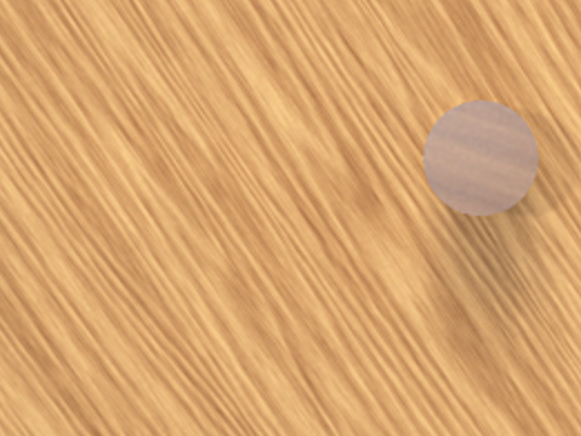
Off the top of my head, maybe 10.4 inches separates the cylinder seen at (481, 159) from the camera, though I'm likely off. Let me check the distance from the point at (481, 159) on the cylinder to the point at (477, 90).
Close to 3 inches.
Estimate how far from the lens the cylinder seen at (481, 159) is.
13.7 inches, roughly.
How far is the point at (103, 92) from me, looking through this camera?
Maybe 17.3 inches.
